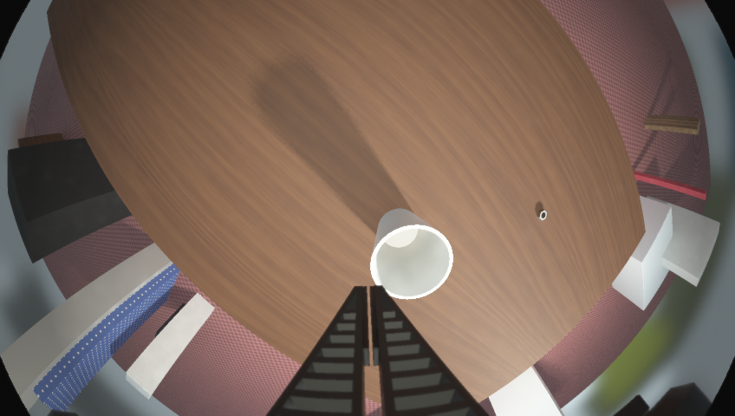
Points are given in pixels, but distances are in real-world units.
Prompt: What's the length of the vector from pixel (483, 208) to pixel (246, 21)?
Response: approx. 14.8in

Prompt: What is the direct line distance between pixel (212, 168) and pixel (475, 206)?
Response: approx. 12.9in

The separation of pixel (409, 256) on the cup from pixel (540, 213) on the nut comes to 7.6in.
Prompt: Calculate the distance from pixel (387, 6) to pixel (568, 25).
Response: approx. 66in

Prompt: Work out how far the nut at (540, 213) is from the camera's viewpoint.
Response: approx. 10.9in

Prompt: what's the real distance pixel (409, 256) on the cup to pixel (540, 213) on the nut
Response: 7.6in

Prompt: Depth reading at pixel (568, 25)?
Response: approx. 34.2in

